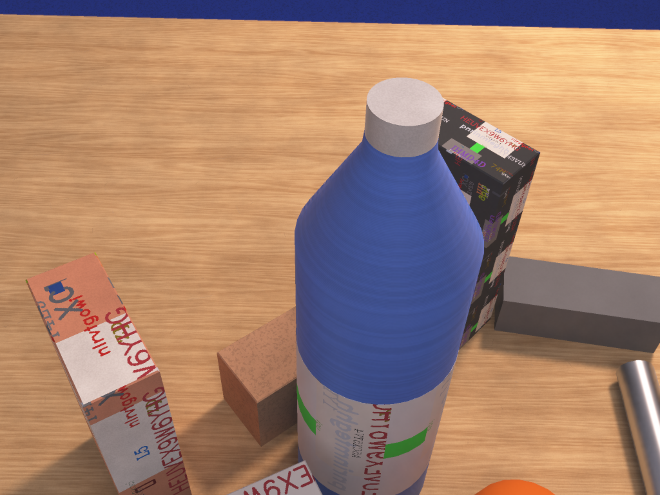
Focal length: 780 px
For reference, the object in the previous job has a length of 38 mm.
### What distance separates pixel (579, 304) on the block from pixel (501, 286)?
Approximately 59 mm.

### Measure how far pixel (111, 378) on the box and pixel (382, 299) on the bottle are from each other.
About 140 mm apart.

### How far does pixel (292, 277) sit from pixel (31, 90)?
It comes to 364 mm.

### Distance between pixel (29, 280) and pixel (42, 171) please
My estimate is 336 mm.

